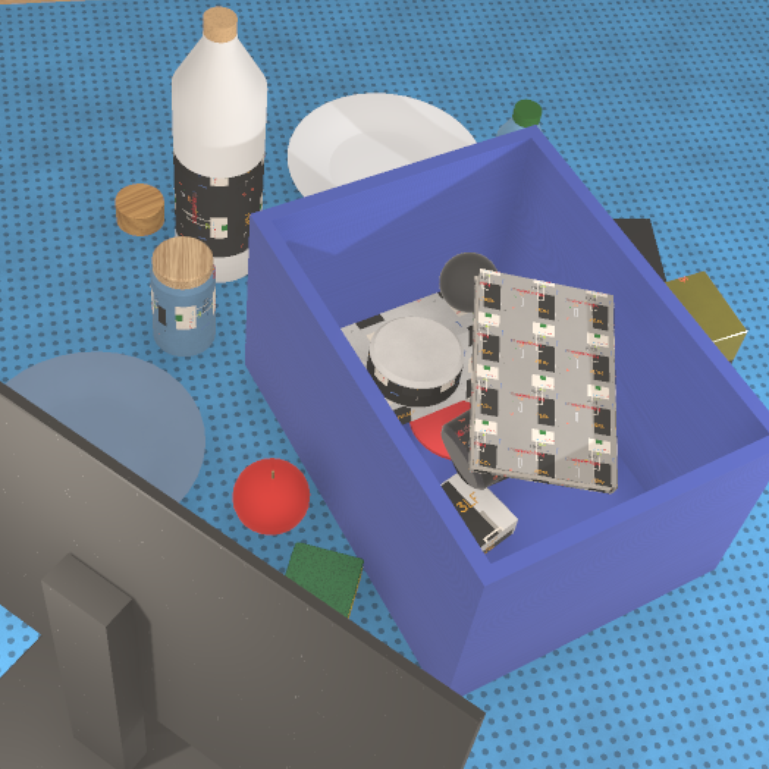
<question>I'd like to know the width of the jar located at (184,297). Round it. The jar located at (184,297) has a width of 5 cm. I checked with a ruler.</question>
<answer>5 cm wide.</answer>
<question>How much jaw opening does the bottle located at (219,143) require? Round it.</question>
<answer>7 cm wide.</answer>
